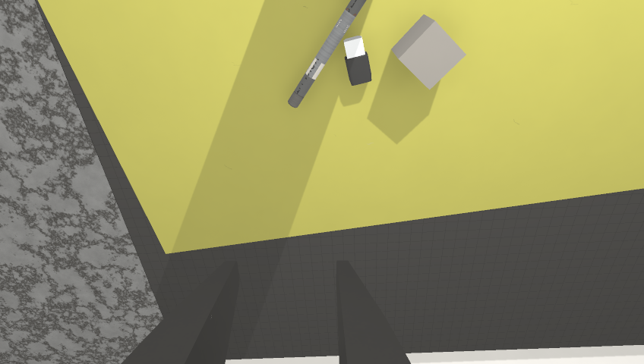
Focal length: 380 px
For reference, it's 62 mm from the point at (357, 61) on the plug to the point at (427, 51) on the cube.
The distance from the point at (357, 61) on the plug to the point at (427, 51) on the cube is 62 mm.
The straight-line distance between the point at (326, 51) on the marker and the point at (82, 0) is 217 mm.
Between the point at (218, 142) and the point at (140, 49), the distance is 111 mm.
